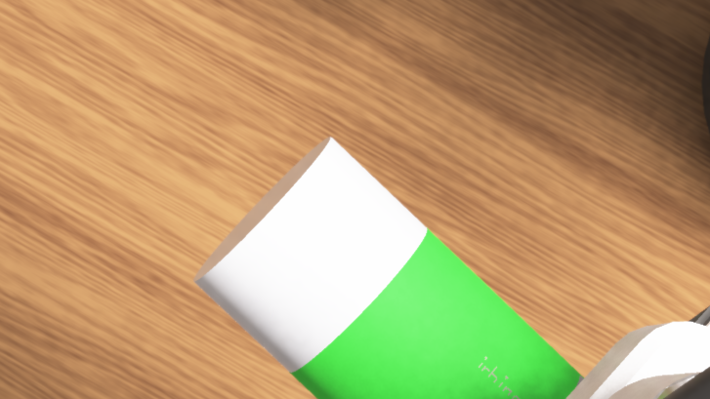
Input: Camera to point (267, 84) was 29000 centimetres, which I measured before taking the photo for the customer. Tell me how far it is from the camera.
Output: I think there's been a mix-up: it looks like 158.5 centimetres, not 29000 centimetres.
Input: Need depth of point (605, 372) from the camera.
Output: 106.2 centimetres.
